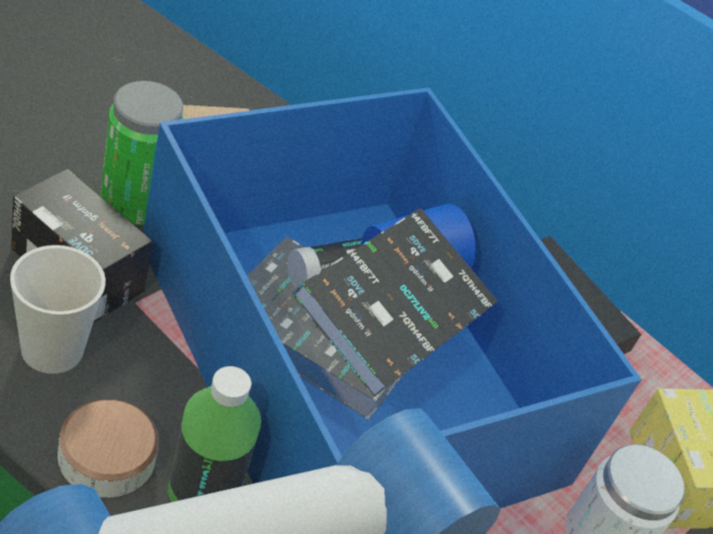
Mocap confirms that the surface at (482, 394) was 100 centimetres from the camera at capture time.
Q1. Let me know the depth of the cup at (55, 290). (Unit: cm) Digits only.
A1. 92

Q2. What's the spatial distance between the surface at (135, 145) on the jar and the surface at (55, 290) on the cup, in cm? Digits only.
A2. 13.8

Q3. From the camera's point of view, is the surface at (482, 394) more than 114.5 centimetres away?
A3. Nope.

